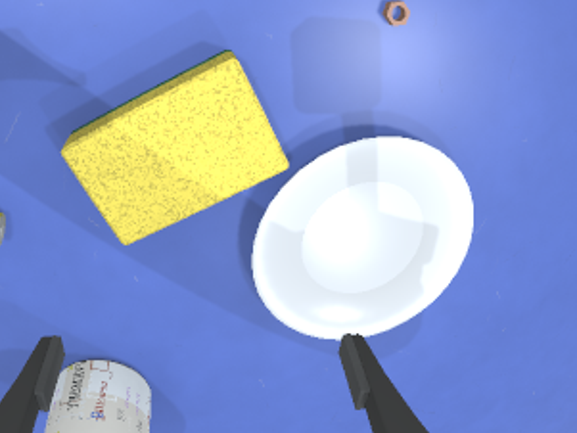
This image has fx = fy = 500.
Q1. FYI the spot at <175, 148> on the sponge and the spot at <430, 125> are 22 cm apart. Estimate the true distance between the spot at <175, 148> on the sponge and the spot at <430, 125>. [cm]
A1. 22

